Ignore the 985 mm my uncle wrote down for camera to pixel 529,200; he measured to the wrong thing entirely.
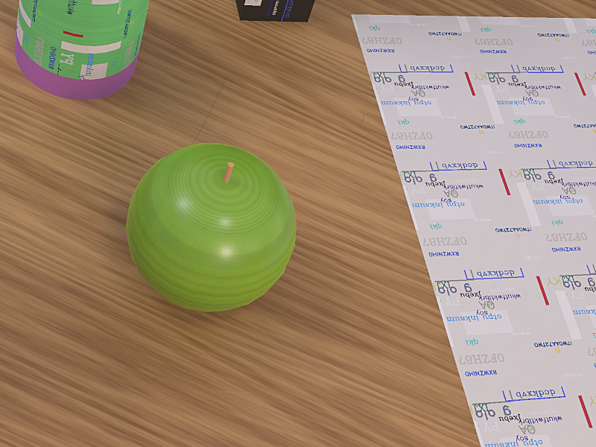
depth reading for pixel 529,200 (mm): 705
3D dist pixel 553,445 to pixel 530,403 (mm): 22
